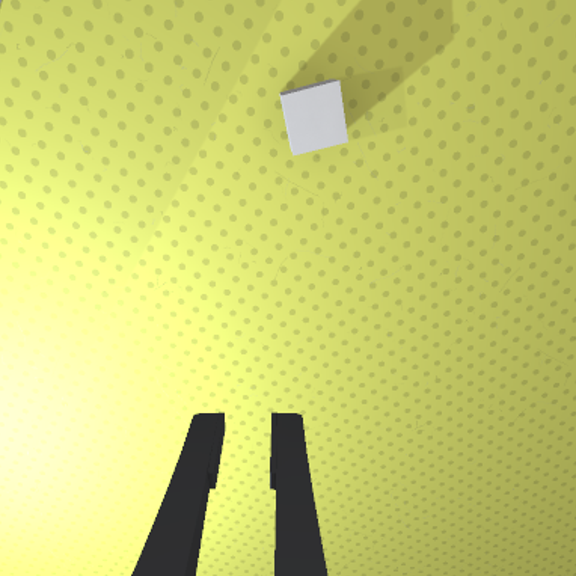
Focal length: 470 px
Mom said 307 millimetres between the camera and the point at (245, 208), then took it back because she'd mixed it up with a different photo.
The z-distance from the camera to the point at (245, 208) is 443 millimetres.
